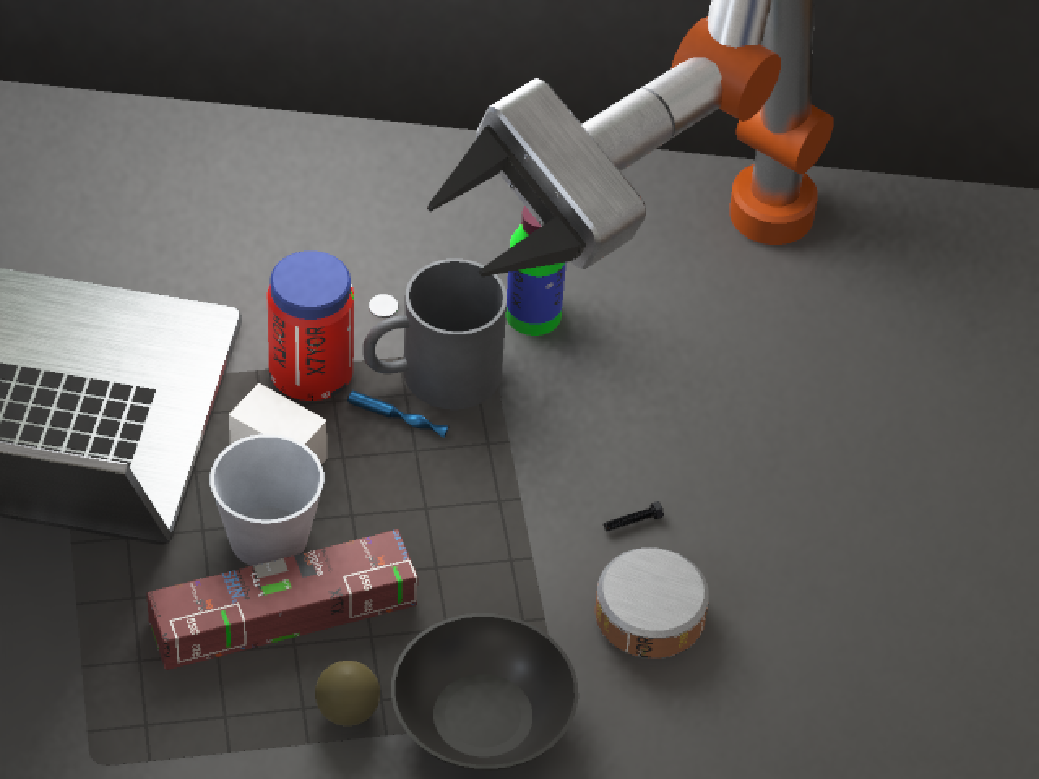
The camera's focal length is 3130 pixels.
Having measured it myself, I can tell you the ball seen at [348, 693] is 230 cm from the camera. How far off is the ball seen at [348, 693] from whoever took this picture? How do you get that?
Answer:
Depth ≈ 230.0 cm (given)
There's nothing to calculate: the depth is 230.0 cm.
